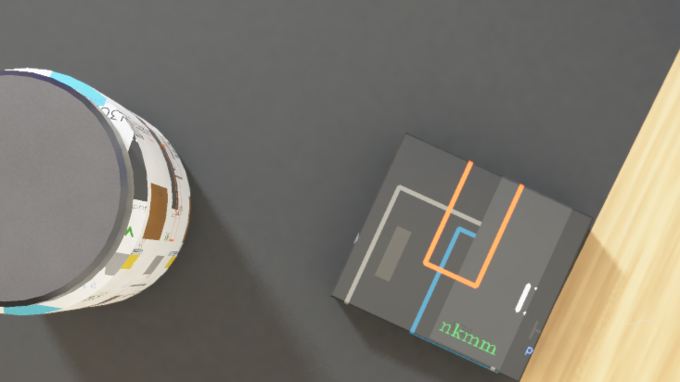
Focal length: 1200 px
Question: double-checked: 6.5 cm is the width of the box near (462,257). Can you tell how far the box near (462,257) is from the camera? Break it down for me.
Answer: Actual size = 6.5 cm (from the question)
Edges: (367, 213), (556, 300)
Apparent size = sqrt((556 - 367)^2 + (300 - 213)^2) = 208 px
Distance from the camera = focal length * actual size / apparent size = 1200 * 6.5 / 208 = 37.5 cm
